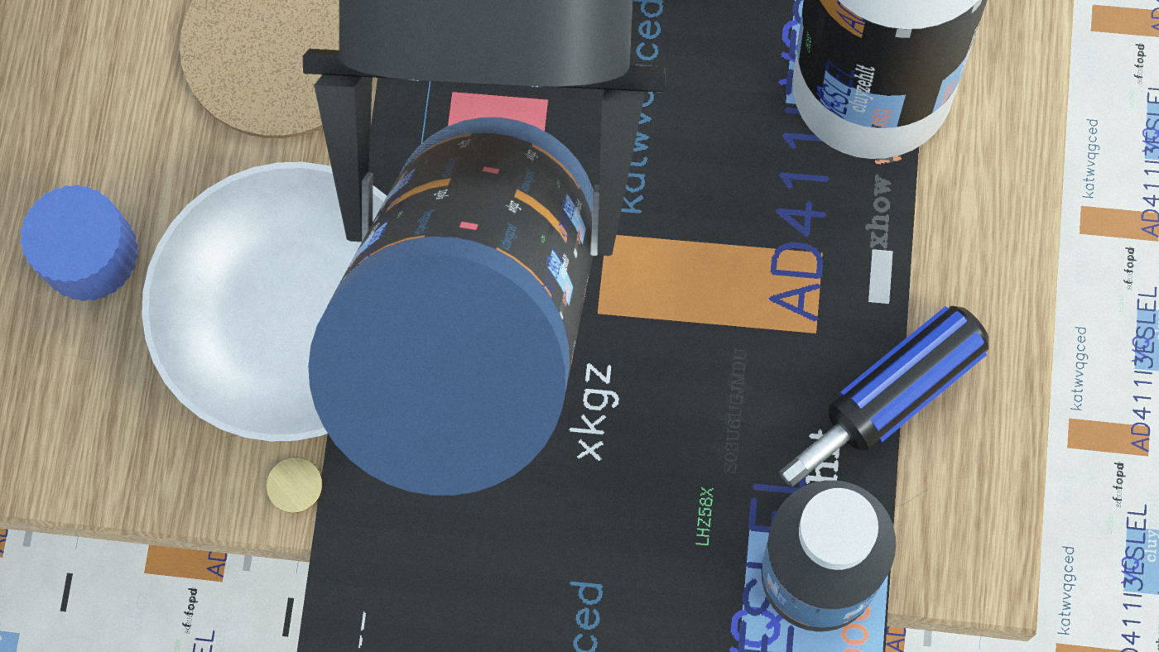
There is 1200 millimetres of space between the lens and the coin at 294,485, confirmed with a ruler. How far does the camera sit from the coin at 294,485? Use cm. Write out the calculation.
Depth = 120.0 cm, as given
Answer: 120.0 cm
